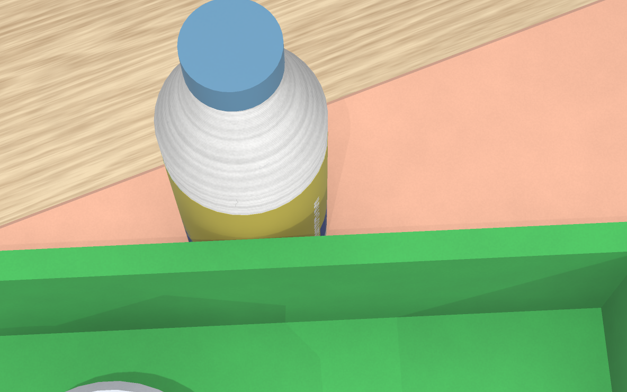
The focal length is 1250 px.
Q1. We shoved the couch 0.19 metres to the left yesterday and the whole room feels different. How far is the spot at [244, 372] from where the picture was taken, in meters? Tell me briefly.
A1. Close to 0.48 metres.

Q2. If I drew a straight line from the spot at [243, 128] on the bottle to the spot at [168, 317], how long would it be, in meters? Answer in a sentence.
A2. My estimate is 0.13 metres.

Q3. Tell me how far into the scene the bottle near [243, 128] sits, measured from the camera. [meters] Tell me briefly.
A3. About 0.37 metres from the camera.

